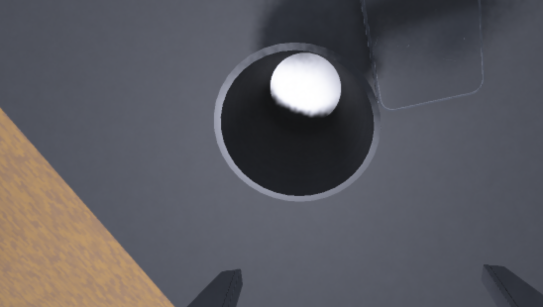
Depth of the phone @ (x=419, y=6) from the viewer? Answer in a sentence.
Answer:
The z-distance from the camera to the phone @ (x=419, y=6) is 20.1 cm.
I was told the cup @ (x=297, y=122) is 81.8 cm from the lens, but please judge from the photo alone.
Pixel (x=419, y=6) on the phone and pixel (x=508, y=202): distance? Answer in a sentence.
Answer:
The vector from pixel (x=419, y=6) on the phone to pixel (x=508, y=202) has a length of 16 cm.
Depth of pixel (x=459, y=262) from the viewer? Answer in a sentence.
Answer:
The distance between the lens and pixel (x=459, y=262) is 27.4 cm.
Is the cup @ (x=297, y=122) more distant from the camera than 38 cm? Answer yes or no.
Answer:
no
